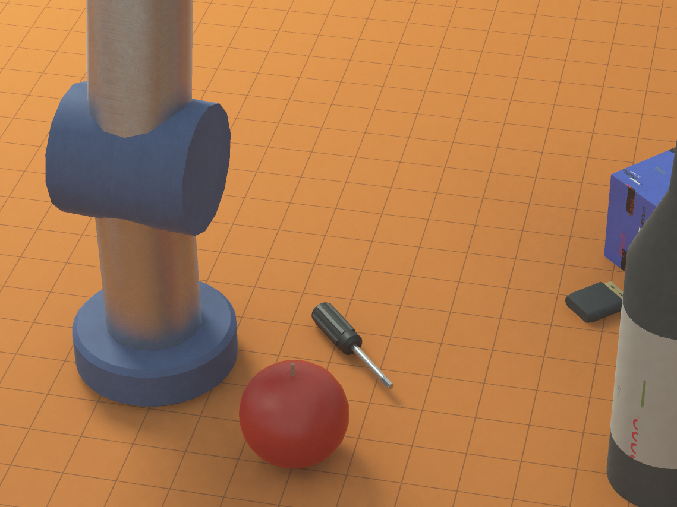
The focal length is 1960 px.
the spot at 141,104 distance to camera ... 1.3 m
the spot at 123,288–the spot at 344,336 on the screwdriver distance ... 0.17 m
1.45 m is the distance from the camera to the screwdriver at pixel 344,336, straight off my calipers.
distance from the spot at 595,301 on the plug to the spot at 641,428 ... 0.22 m
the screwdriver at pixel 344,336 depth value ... 1.45 m
